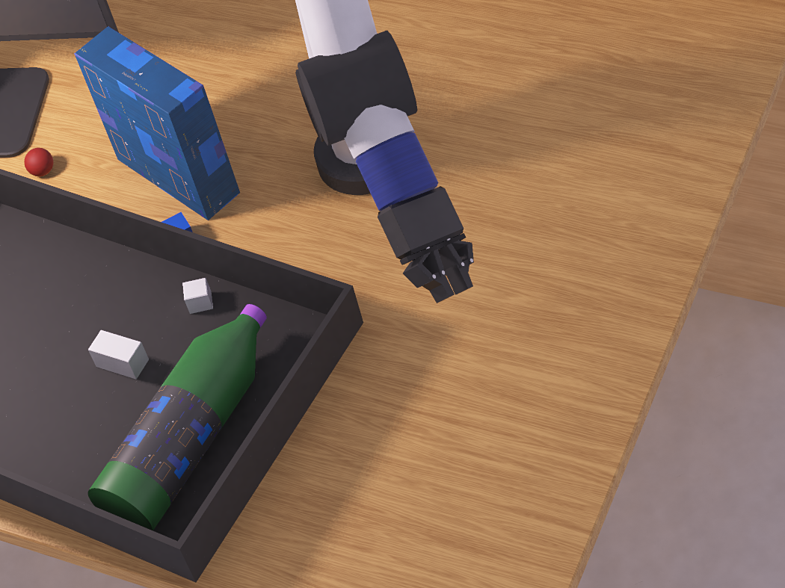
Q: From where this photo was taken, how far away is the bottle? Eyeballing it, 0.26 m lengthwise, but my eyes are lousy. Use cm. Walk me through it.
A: Actual size ≈ 31.6 cm
Edges: (117, 515), (258, 307)
Apparent size = sqrt((258 - 117)^2 + (515 - 307)^2) = 251 px
Focal length ≈ 1900 px
Depth = focal length * actual size / apparent size = 1900 * 31.6 / 251 = 239.2 cm
